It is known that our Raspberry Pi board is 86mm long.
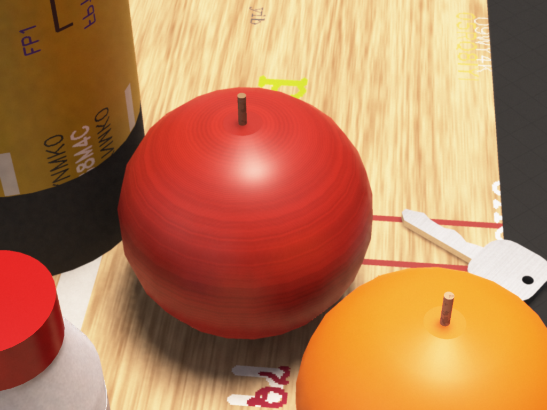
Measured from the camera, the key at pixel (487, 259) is 370mm away.
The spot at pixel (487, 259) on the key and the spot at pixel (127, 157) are 128mm apart.
